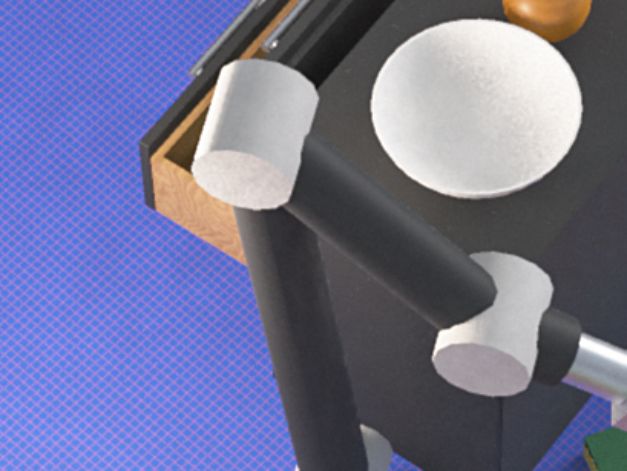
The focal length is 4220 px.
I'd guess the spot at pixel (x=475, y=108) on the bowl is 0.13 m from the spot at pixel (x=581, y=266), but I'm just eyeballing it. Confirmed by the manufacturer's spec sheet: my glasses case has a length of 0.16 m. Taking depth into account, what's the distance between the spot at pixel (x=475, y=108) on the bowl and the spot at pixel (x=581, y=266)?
It's about 0.18 m.

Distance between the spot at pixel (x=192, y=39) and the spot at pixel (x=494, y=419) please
Around 0.67 m, point to point.

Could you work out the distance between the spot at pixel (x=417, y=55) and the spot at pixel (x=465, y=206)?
Just about 0.15 m.

